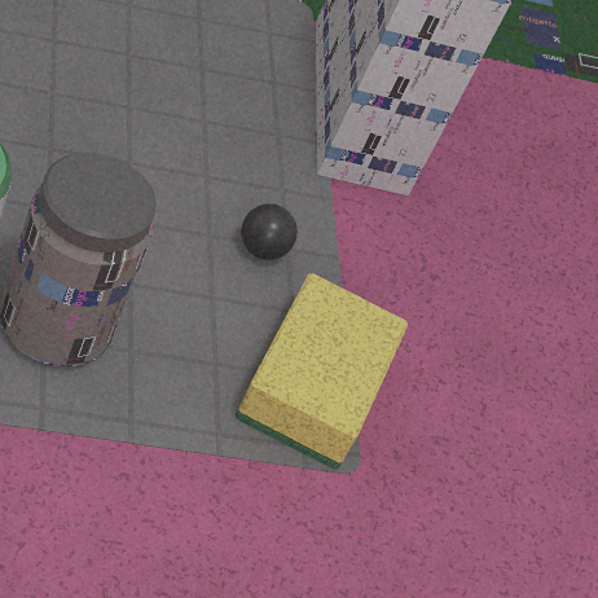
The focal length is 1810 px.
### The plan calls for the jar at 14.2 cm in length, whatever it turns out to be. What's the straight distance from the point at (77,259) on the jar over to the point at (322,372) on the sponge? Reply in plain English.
Approximately 16.9 cm.

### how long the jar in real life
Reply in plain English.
It's 12.4 cm long.

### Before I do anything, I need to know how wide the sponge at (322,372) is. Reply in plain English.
About 6.7 cm across.

